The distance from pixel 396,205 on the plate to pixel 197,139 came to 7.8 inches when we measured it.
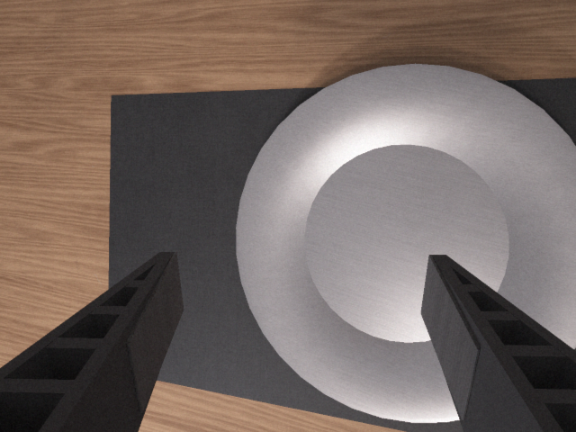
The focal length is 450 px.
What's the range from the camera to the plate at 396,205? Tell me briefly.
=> 14.5 inches.
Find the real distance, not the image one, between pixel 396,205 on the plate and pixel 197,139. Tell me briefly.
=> It comes to 7.8 inches.
